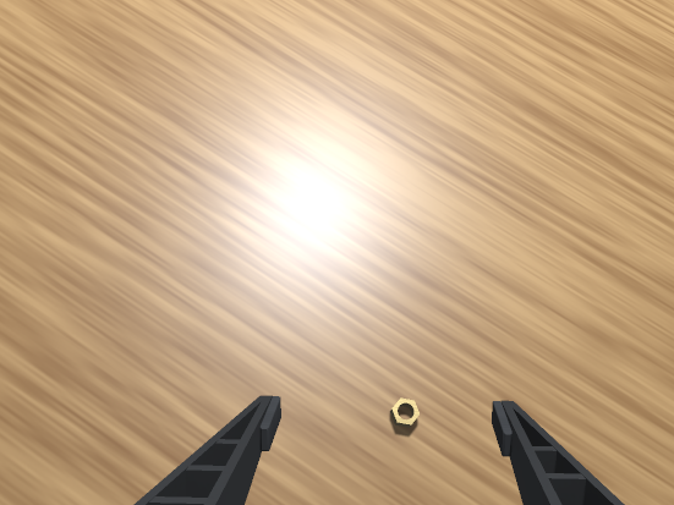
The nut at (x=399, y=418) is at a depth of 270 millimeters.
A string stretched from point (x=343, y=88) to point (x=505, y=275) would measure 120 millimeters.
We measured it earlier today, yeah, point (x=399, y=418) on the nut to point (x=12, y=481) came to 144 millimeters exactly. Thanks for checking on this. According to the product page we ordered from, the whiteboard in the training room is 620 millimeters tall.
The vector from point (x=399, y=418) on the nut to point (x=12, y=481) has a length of 144 millimeters.
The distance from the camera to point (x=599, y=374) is 304 millimeters.
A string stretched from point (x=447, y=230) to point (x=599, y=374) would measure 94 millimeters.
